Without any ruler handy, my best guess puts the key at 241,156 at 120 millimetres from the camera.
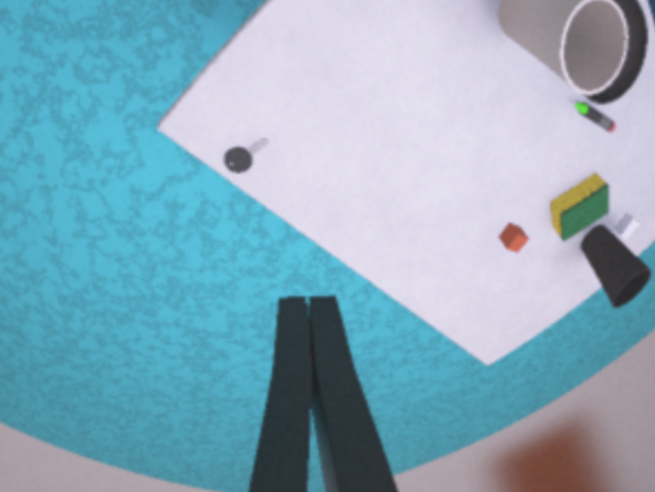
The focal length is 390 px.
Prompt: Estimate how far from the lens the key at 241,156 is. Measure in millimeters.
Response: 350 millimetres

